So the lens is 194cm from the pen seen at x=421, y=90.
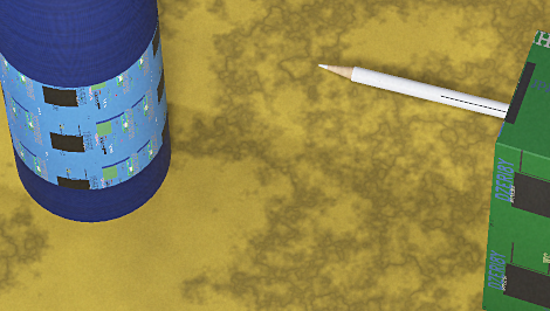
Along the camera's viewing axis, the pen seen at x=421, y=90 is 194cm out.
